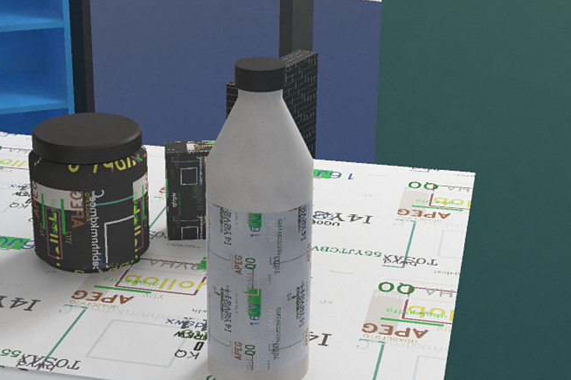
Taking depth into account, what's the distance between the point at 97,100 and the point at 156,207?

Estimated: 3219mm.

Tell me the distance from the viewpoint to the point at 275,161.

That's 670mm.

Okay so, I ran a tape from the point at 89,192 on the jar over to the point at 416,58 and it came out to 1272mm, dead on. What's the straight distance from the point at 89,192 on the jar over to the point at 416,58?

I get 1272mm.

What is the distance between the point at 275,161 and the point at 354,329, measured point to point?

Straight line: 176mm.

